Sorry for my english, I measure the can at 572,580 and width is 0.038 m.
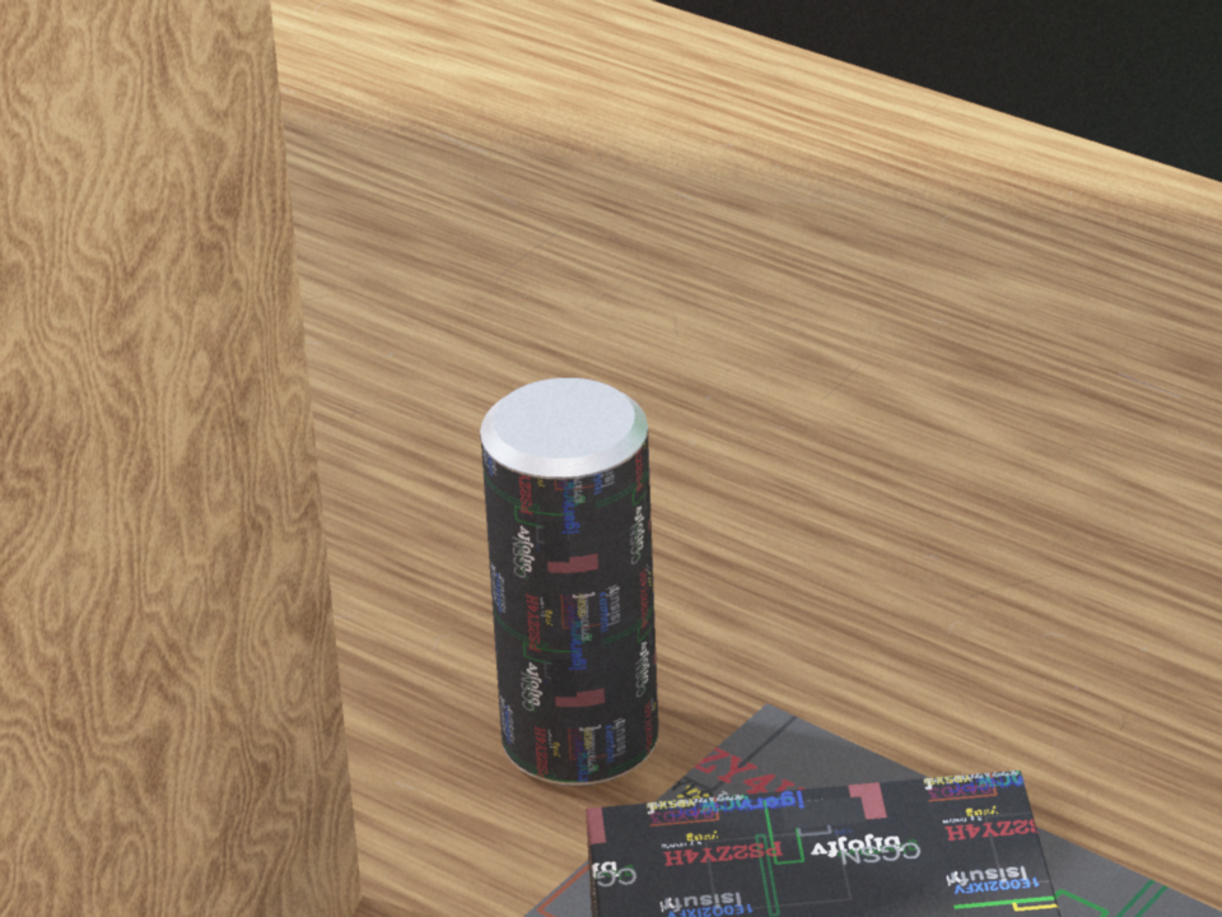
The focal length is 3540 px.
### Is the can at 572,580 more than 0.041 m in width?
No

